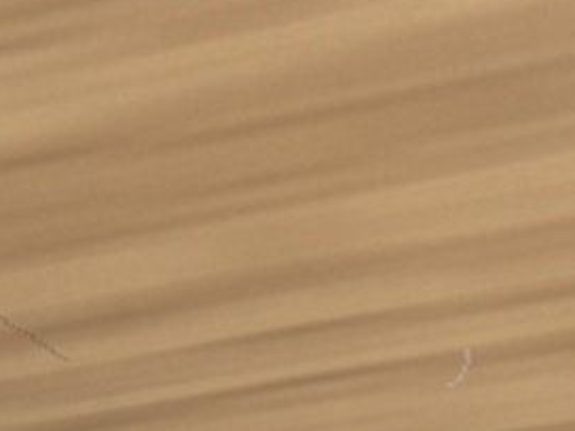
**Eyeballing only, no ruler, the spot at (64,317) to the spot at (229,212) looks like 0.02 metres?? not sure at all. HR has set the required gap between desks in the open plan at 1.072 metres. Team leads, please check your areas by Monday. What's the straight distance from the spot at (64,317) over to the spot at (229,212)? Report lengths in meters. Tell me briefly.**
About 0.027 metres.

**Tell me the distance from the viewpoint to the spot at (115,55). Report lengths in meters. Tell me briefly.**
About 0.096 metres.

